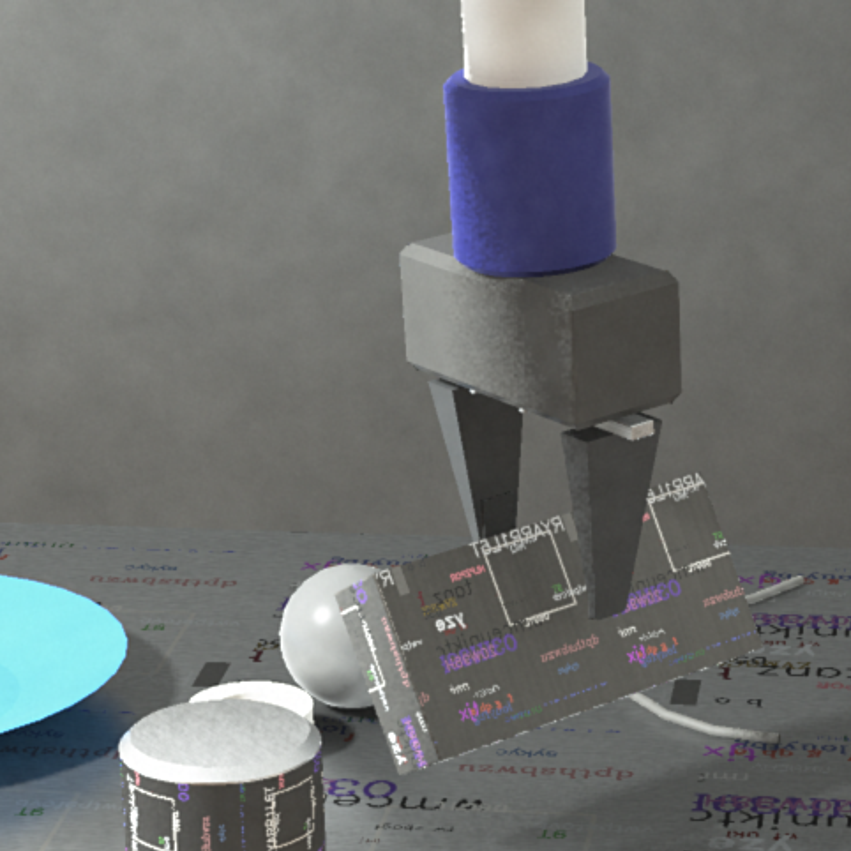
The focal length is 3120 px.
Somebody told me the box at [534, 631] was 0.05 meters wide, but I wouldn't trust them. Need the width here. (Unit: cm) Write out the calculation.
Distance from the camera ≈ 129.5 cm
Edges: (517, 530), (581, 712)
Size in the image = √((581 − 517)² + (712 − 530)²) = 193 px
Physical size = distance from the camera × size in the image ÷ focal length = 129.5 × 193 ÷ 3120 = 8.0 cm
